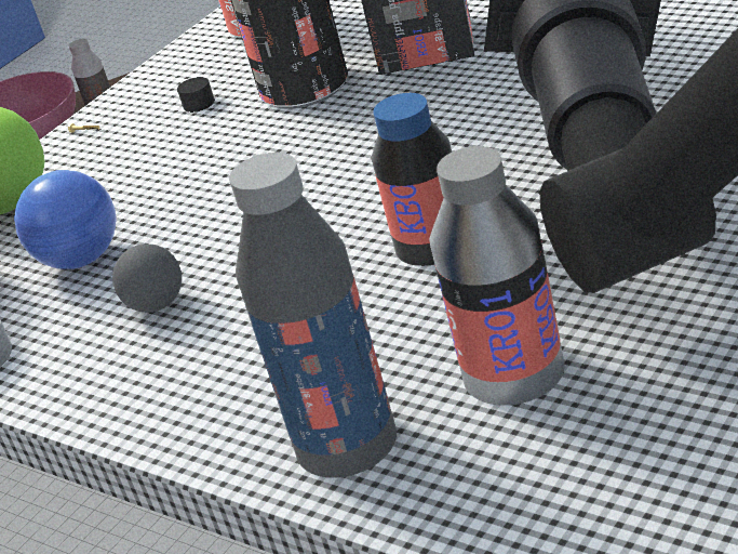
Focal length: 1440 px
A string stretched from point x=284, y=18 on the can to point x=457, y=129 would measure 143 millimetres.
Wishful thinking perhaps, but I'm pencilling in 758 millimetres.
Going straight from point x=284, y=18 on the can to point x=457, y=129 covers 143 millimetres.
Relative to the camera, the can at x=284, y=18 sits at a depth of 976 millimetres.
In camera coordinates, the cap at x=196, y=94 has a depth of 1042 millimetres.
